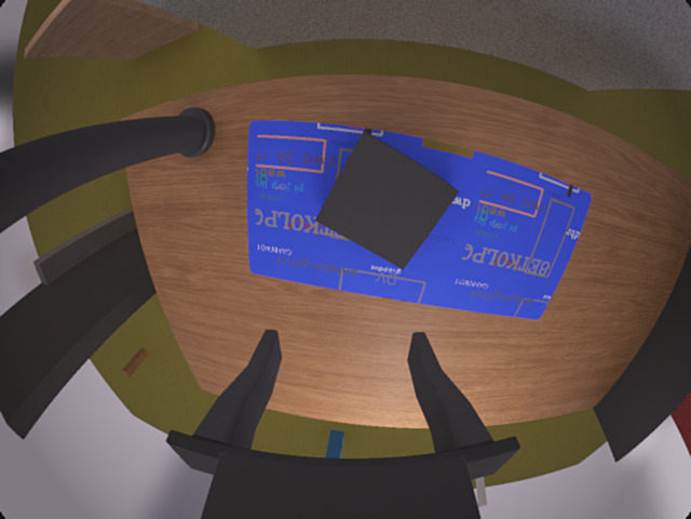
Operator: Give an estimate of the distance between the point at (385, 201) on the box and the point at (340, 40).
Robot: I'd say 36.4 in.
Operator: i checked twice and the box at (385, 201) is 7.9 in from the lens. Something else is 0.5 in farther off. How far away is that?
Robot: That comes to 8.4 in.
